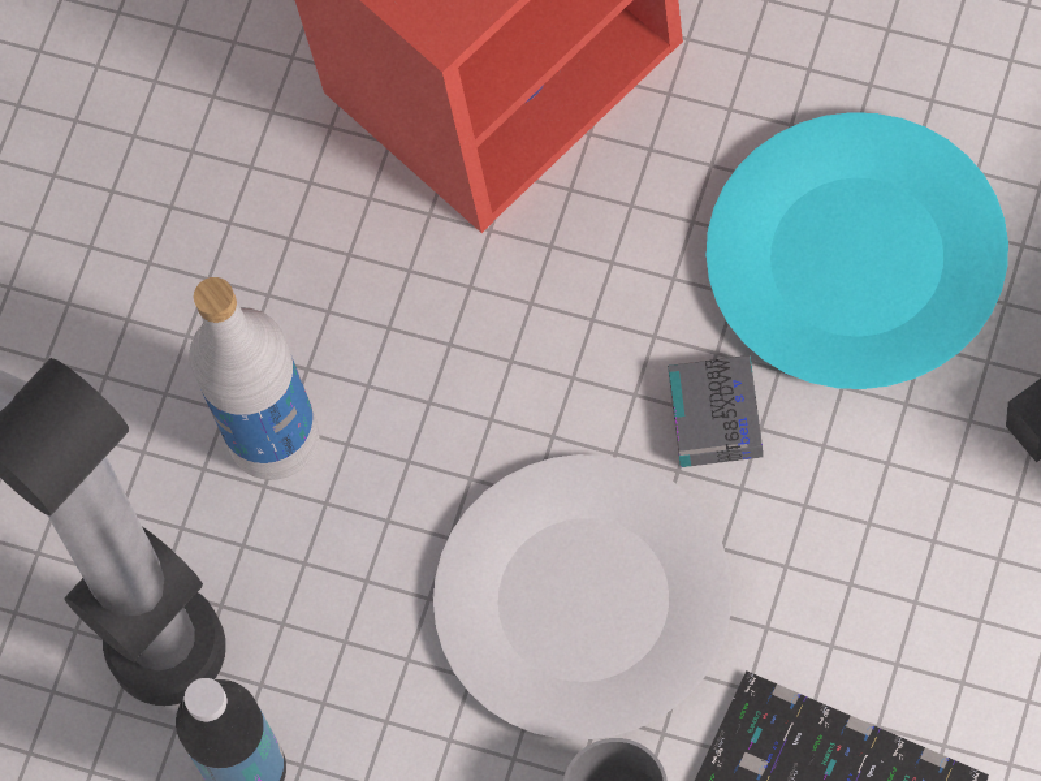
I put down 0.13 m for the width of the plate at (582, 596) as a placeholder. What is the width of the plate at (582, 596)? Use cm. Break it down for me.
Distance from the camera ≈ 297.4 cm
Opposite edges: (433, 596), (730, 596)
Size in pixels = 730 - 433 = 297 px
Focal length ≈ 3730 px
Physical size = distance from the camera × size in pixels / focal length = 297.4 × 297 / 3730 = 23.7 cm
